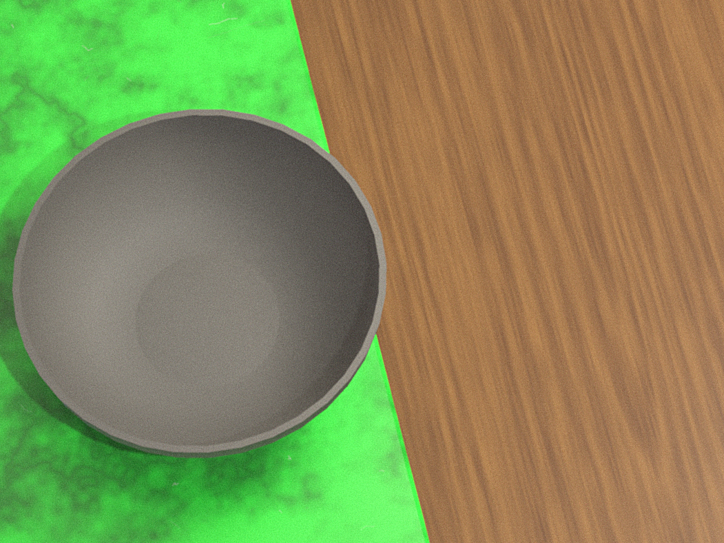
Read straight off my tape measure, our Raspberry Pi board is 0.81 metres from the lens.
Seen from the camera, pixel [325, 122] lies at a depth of 2.46 metres.
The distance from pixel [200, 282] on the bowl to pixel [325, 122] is 1.01 metres.
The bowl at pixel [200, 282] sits 1.46 metres from the camera.
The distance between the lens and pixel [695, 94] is 2.46 metres.
